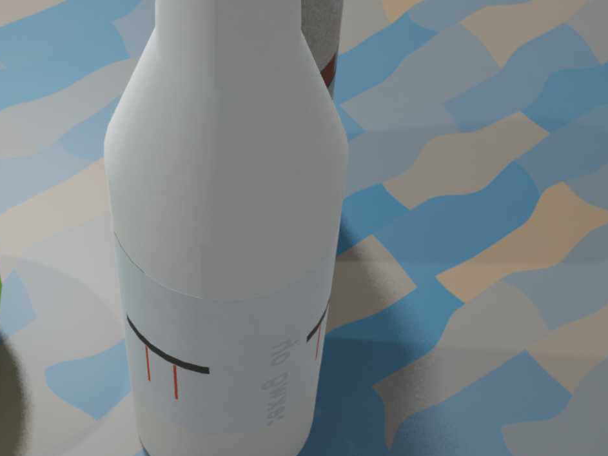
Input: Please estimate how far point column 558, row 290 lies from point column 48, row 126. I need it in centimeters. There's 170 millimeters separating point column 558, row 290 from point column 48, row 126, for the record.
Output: 17
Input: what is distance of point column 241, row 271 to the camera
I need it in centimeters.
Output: 24.7
